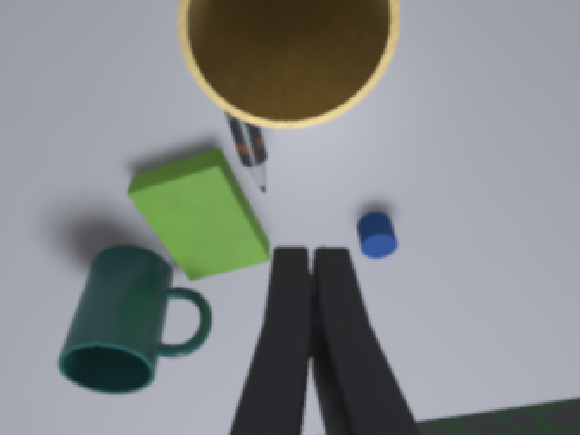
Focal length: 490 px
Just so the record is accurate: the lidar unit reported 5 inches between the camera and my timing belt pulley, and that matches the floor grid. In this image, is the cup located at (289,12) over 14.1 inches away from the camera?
No.
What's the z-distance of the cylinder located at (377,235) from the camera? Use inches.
13.9 inches.
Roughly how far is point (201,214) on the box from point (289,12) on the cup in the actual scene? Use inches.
5.9 inches.
